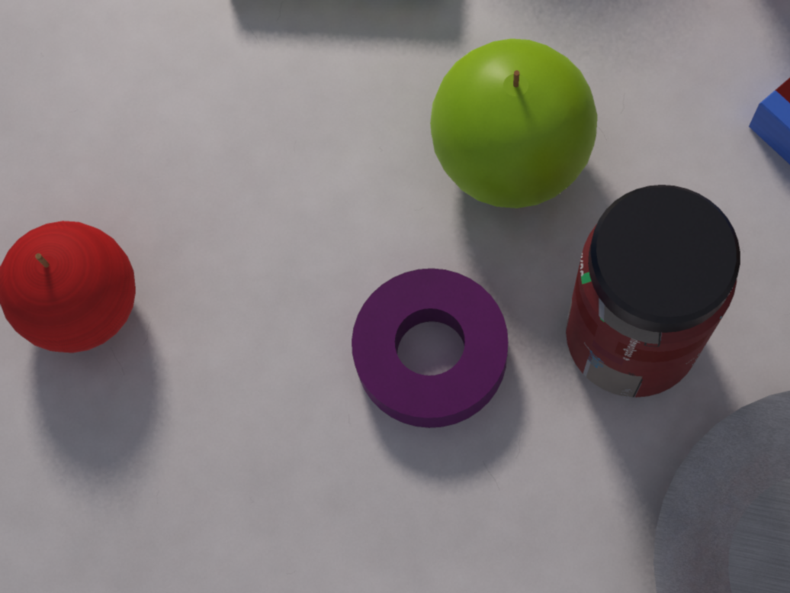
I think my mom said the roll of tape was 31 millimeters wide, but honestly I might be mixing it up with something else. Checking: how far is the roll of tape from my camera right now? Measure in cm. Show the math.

Real size ~ 7.1 cm
Edges: (351, 340), (506, 355)
Apparent size = sqrt((506 - 351)**2 + (355 - 340)**2) = 156 px
Focal length ~ 1180 px
Distance = focal length * real size / apparent size = 1180 * 7.1 / 156 = 53.7 cm
